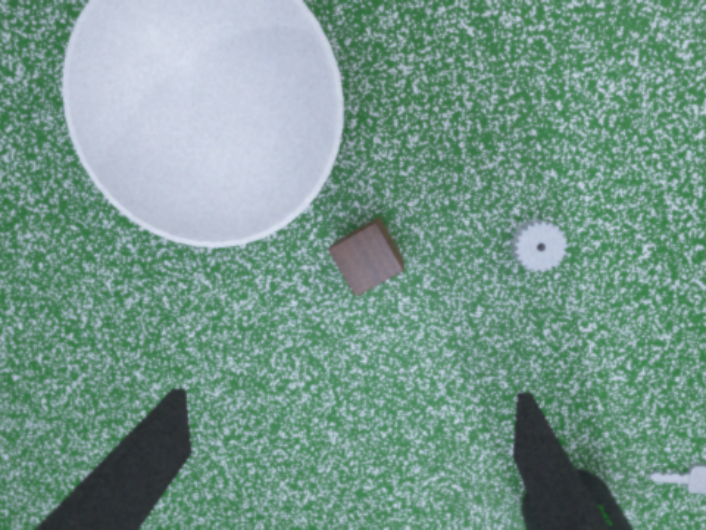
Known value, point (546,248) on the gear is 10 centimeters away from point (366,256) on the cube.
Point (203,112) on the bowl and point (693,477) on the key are 37.5 centimeters apart.
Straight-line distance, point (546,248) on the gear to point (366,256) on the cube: 10 centimeters.
